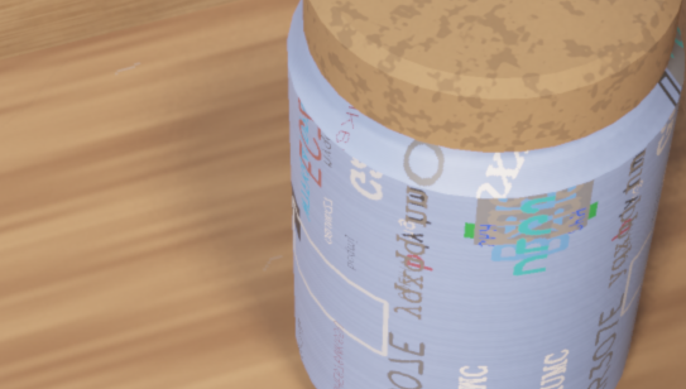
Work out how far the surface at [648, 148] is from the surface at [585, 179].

1.3 cm

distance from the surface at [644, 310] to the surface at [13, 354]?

11.7 cm

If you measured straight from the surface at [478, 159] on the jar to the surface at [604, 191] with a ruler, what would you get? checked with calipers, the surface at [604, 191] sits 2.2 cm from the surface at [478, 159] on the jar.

2.2 cm

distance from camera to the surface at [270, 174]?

40 cm

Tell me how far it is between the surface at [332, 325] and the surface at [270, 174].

7.3 cm

